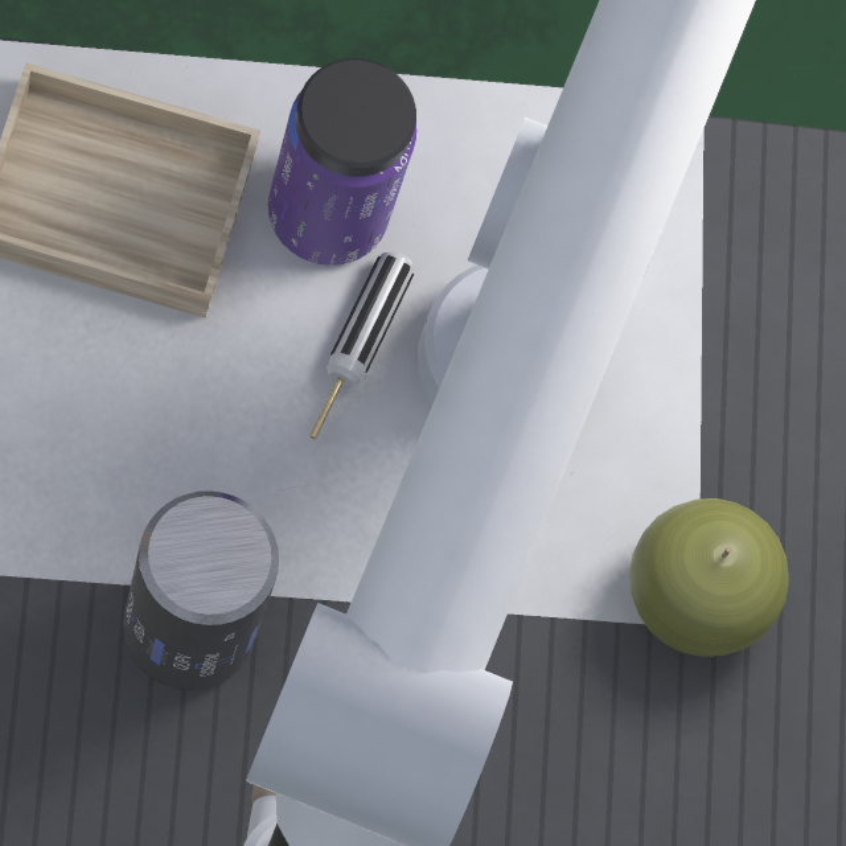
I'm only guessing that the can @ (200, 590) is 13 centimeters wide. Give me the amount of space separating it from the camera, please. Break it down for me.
Actual size ≈ 6.4 cm
Endpoints: (134, 571), (265, 609)
Apparent size = √((265 − 134)² + (609 − 571)²) = 136 px
Focal length ≈ 3790 px
Distance from the camera = focal length × actual size ÷ apparent size = 3790 × 6.4 ÷ 136 = 178.4 cm
